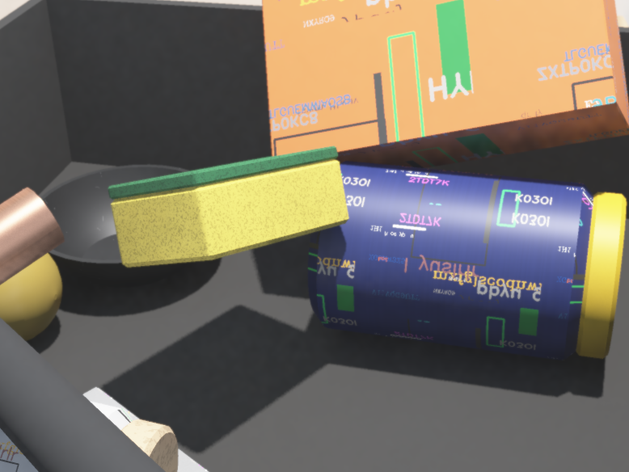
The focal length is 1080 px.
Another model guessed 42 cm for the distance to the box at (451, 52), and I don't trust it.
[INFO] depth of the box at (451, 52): 52 cm.
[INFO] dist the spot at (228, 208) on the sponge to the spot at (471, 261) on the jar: 12.2 cm.
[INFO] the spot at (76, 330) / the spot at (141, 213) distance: 13.7 cm.
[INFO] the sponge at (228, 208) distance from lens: 44.3 cm.
